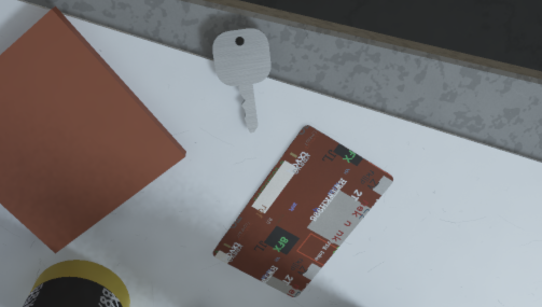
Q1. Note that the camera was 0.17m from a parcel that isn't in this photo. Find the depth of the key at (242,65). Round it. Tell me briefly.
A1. About 0.26m.

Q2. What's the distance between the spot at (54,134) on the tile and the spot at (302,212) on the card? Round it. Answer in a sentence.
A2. It comes to 0.12m.

